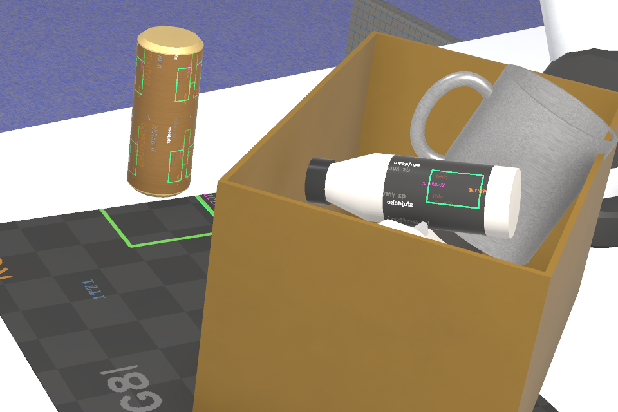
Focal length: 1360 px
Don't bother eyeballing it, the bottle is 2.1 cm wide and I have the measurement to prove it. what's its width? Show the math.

Real size ~ 2.1 cm (from the question)
There's nothing to calculate: the width is 2.1 cm.
